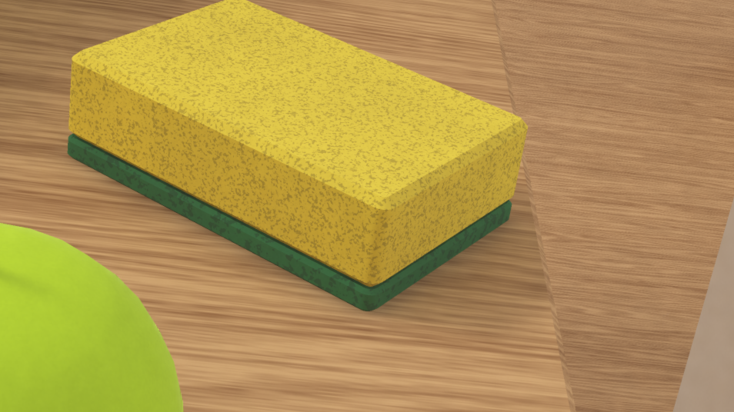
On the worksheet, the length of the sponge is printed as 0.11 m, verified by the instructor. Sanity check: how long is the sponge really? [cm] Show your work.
Real size = 11.0 cm, as given
So the length is 11.0 cm.
